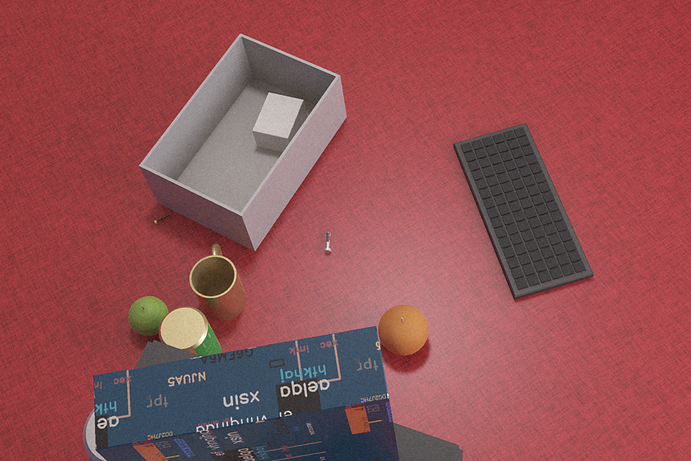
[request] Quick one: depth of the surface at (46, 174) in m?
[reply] 1.78
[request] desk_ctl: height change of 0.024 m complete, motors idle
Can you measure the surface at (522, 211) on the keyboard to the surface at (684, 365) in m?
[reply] 0.34
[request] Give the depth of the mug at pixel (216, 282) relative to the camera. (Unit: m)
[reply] 1.64
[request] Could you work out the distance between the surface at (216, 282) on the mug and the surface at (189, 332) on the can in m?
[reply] 0.17
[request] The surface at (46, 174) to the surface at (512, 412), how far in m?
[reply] 0.9
